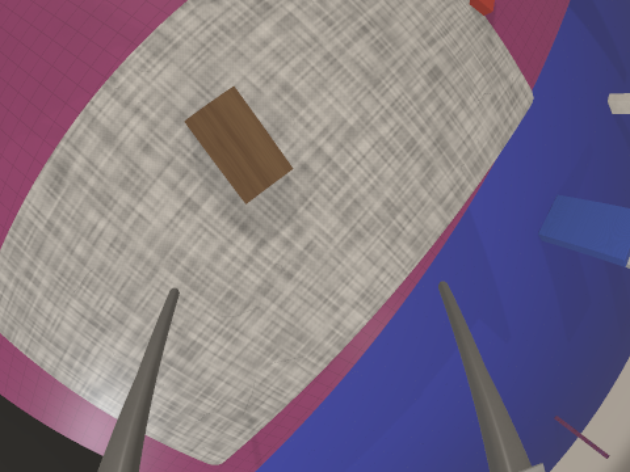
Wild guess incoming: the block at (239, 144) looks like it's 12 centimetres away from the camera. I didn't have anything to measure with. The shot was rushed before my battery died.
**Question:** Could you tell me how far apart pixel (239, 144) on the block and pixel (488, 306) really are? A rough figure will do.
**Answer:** 128 centimetres.

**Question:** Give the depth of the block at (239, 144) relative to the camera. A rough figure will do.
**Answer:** 17 centimetres.

